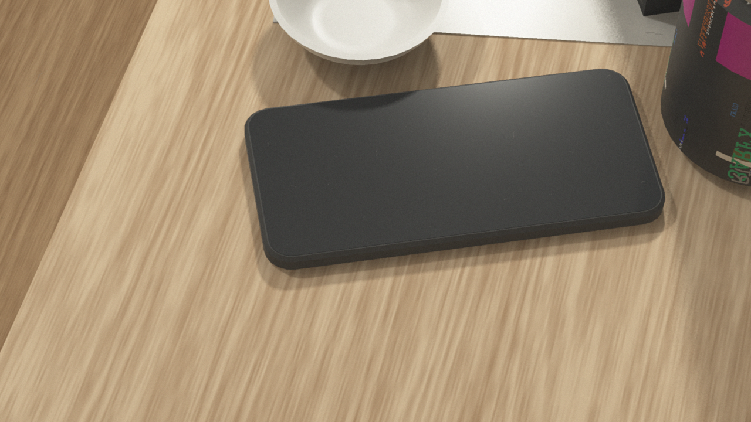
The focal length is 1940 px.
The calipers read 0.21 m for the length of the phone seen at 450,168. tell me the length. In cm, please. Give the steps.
Actual span ≈ 21.0 cm (from the question)
So the length is 21.0 cm.
